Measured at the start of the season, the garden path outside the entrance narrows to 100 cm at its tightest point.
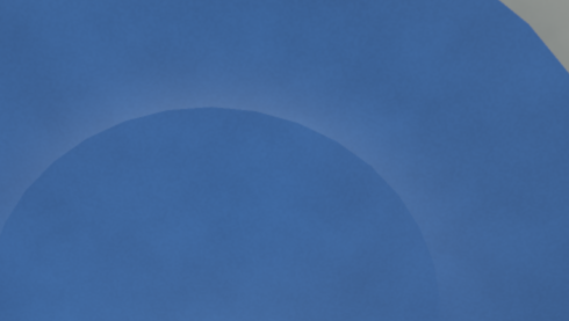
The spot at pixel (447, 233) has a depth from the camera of 17.6 cm.
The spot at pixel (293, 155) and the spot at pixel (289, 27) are 3.5 cm apart.
